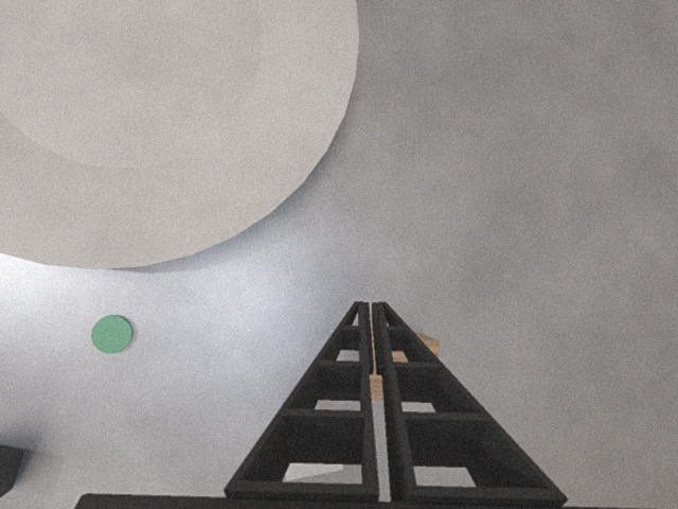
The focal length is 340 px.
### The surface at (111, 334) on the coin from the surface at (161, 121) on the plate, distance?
122 millimeters

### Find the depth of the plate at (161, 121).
194 millimeters

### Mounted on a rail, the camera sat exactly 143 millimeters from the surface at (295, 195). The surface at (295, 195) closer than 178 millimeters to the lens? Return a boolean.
true

